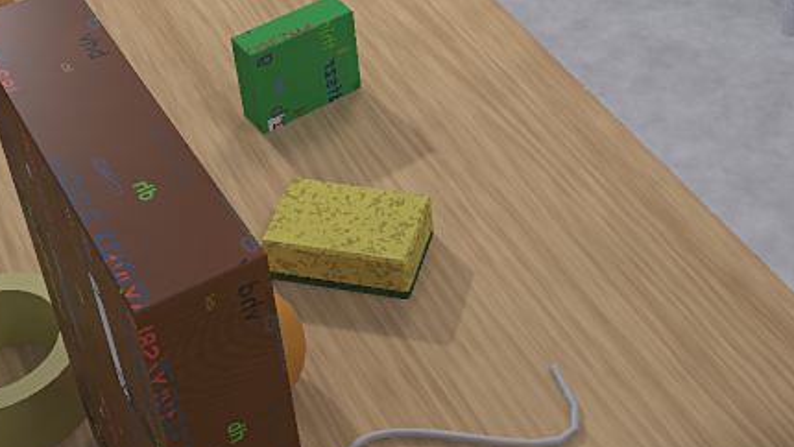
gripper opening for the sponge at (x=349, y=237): 67 mm.
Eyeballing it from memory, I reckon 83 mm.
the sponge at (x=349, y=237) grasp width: 67 mm.
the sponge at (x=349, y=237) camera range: 882 mm.
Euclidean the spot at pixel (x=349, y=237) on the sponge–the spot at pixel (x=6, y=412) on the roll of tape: 222 mm.
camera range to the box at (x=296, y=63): 1001 mm.
